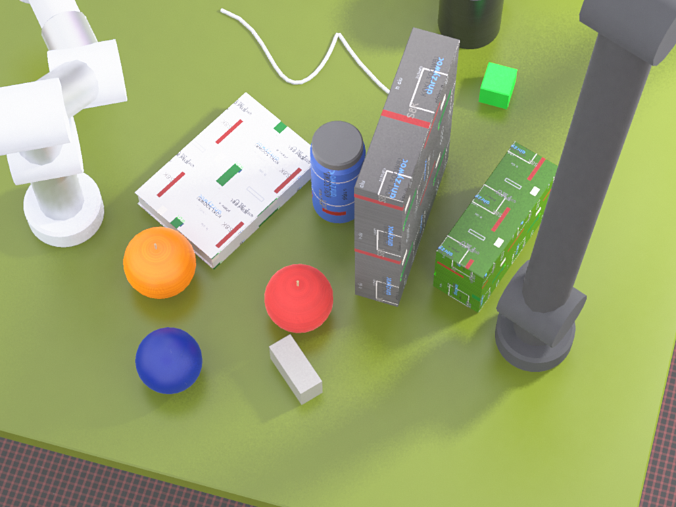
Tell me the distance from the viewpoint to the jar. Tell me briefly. 1.89 m.
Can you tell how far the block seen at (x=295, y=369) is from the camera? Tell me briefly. I'd estimate 1.89 m.
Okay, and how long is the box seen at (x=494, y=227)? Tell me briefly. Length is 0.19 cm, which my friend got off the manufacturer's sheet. About 0.19 m, going by the photo. Is 0.19 cm a typo?
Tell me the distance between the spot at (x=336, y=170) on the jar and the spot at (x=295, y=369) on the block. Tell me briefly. Just about 0.23 m.
